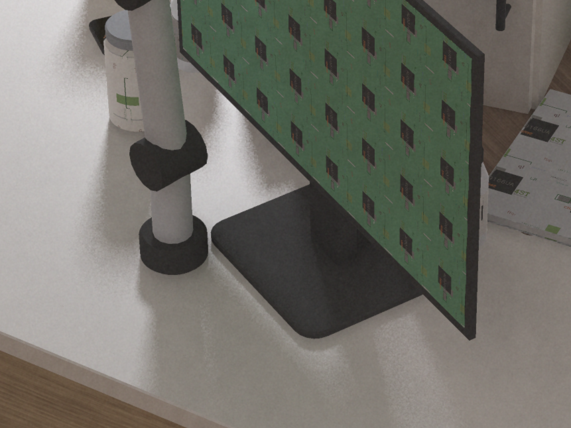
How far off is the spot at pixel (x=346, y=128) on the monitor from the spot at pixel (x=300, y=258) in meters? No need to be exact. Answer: 0.2 m.
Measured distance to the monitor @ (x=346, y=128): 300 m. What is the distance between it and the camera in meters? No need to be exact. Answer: 300 m can't be right. It looks like about 3 m.
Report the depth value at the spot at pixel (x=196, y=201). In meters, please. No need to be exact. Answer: 3.2 m.
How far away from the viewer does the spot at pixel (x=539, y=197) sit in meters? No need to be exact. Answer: 3.2 m.
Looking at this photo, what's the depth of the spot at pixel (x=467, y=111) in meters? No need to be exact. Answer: 2.7 m.
